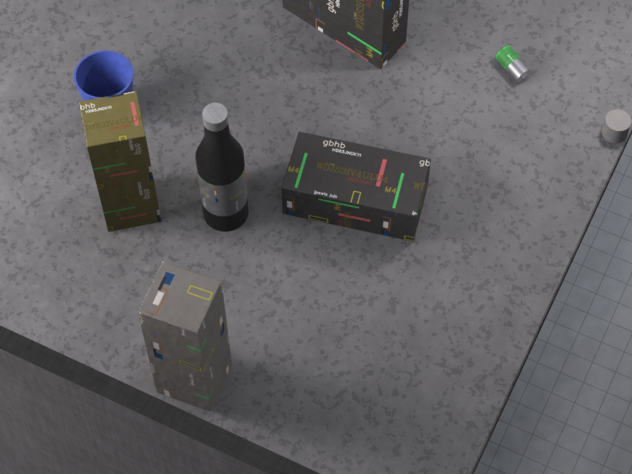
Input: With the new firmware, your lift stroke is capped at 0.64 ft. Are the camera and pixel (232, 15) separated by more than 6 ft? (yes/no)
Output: yes
